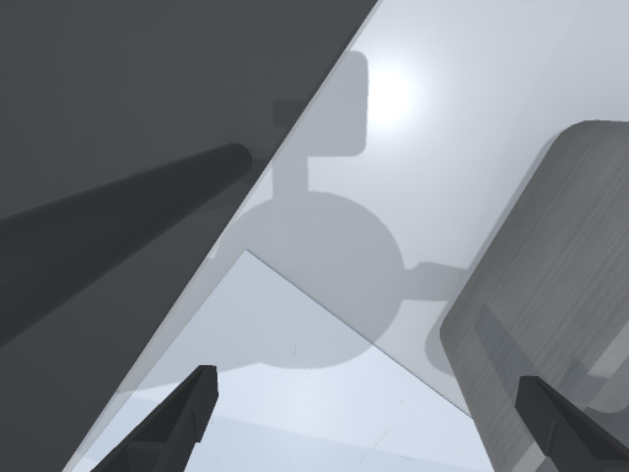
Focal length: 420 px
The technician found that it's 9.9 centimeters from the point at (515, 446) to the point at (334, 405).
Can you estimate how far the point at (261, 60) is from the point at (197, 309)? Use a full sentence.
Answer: From the point at (197, 309) to the point at (261, 60) it is 80 centimeters.
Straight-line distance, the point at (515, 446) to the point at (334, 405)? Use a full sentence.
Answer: The distance from the point at (515, 446) to the point at (334, 405) is 9.9 centimeters.
